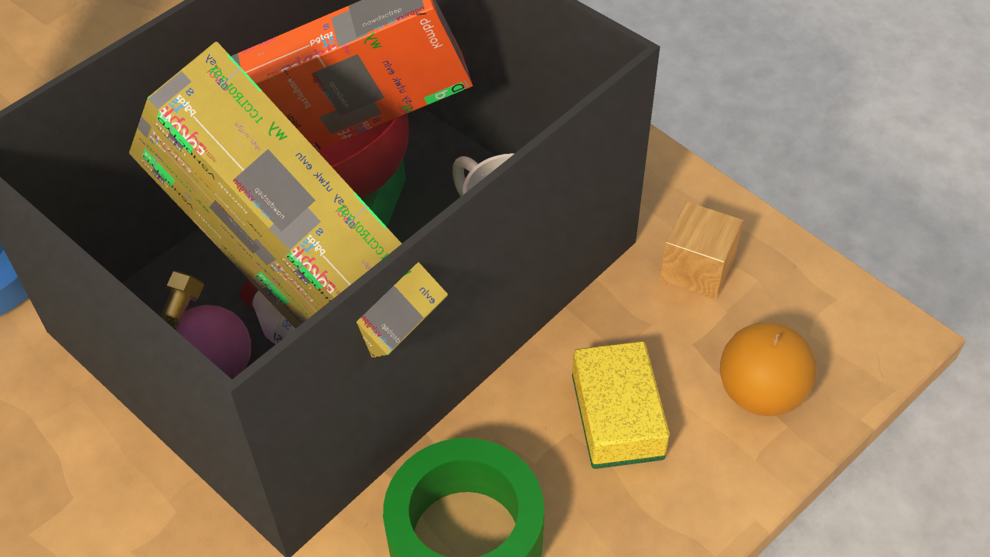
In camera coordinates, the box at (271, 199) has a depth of 734 mm.
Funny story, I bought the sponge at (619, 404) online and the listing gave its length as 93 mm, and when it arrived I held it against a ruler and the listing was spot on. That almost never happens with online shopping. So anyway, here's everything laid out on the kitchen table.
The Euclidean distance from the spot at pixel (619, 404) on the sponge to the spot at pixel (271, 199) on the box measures 313 mm.
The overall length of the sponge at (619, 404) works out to 93 mm.
